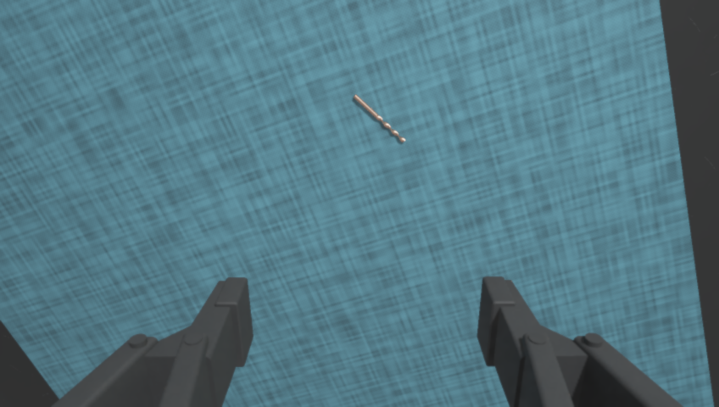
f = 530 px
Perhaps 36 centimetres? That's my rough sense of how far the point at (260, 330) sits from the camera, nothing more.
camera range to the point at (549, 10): 38 centimetres
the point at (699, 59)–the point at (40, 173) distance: 122 centimetres
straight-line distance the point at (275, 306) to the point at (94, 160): 20 centimetres
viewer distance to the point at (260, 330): 50 centimetres
